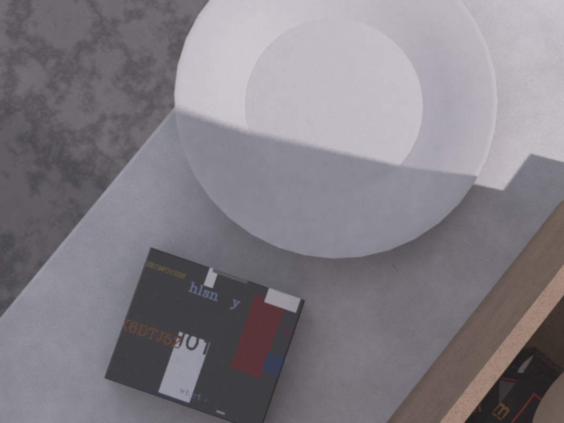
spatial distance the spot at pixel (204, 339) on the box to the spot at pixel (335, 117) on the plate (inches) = 5.5
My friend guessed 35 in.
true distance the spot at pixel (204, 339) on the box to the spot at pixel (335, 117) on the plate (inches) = 5.5
